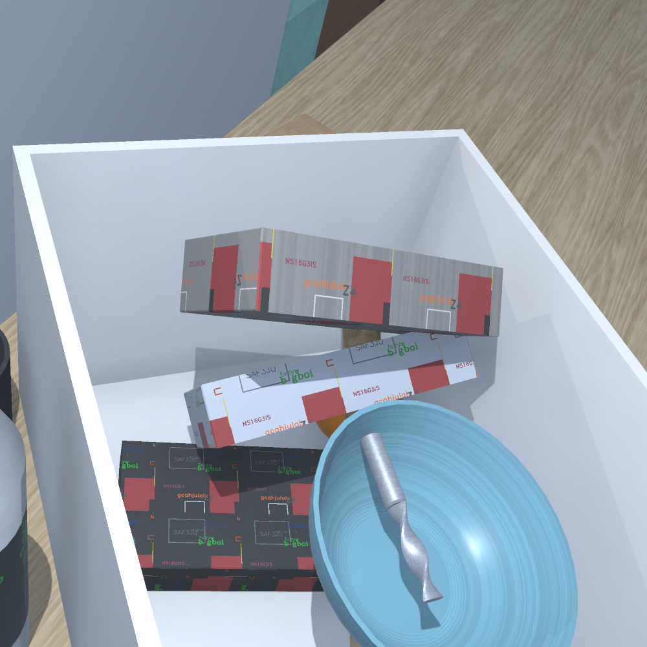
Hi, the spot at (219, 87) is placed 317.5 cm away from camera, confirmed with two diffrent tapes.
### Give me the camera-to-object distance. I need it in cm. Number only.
317.5

